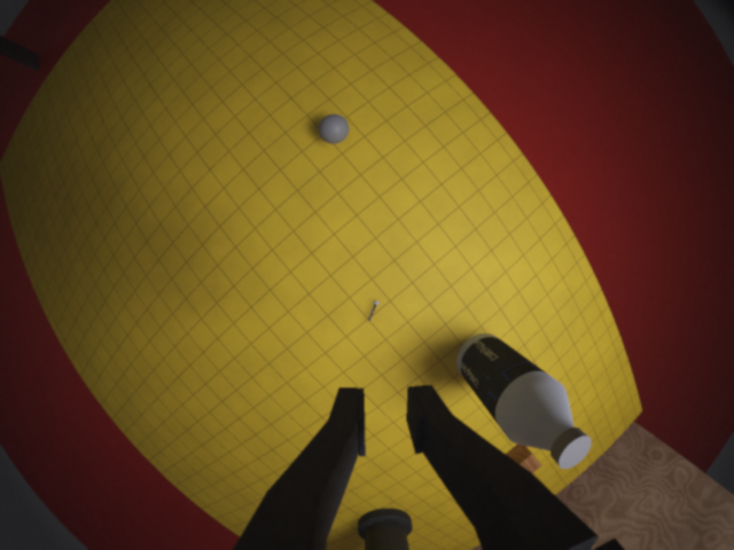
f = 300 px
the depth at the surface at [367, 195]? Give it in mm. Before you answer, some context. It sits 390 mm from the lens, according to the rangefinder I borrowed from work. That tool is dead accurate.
390
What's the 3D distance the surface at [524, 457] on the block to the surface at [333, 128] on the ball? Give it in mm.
590
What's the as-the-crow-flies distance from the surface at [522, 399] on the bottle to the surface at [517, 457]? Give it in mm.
288
